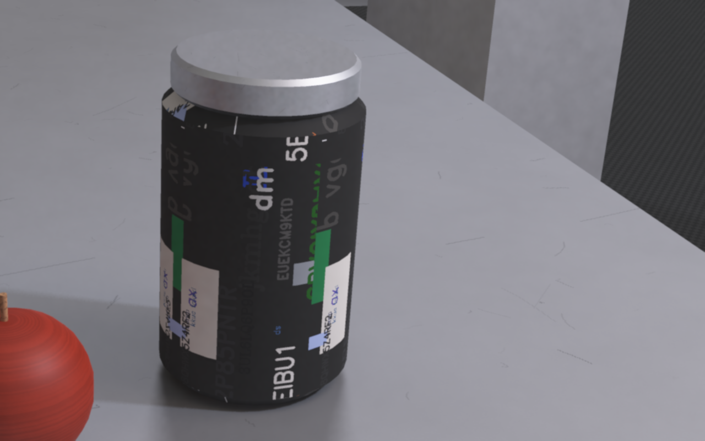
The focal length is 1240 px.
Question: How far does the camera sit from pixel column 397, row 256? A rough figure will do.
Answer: It's 0.64m away.

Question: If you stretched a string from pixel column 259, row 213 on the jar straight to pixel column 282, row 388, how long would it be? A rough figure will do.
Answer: Around 0.08m, point to point.

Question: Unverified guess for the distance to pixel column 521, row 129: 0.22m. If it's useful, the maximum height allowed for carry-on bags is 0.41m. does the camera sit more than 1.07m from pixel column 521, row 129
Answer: no

